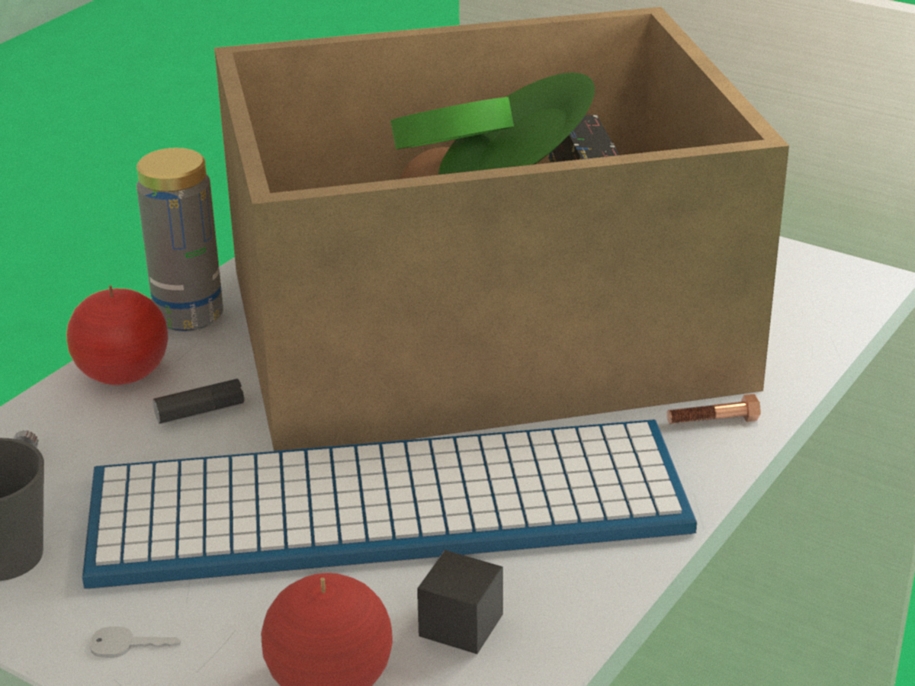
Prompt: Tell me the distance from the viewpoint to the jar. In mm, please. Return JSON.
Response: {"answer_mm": 1360}

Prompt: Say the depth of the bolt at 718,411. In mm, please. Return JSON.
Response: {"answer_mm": 1279}

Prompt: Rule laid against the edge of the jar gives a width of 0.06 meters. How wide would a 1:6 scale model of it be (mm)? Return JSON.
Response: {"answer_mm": 10}

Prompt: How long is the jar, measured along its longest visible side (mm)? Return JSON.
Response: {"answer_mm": 158}

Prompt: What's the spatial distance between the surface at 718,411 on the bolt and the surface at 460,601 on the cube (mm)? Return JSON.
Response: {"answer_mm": 328}

